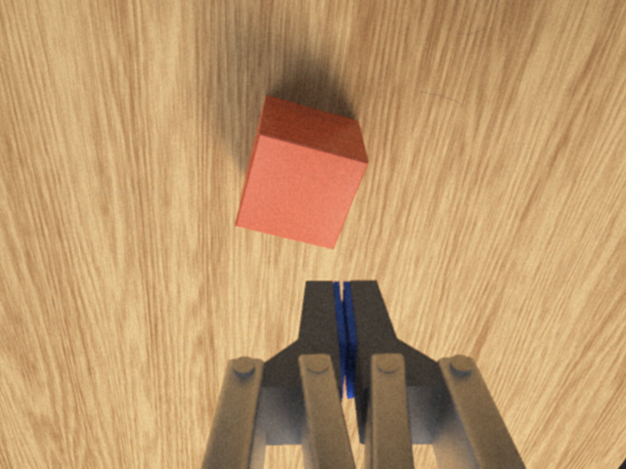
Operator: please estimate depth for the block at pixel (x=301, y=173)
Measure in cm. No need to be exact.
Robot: Around 18 cm.
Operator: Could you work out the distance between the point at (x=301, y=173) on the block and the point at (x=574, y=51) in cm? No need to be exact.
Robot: Around 11 cm.
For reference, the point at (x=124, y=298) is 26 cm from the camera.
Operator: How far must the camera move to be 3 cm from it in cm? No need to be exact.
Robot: 23 cm.
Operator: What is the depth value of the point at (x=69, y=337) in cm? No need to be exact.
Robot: Around 27 cm.
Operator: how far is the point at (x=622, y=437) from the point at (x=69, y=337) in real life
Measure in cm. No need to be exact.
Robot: Around 34 cm.
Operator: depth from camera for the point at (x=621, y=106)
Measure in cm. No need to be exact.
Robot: Around 21 cm.
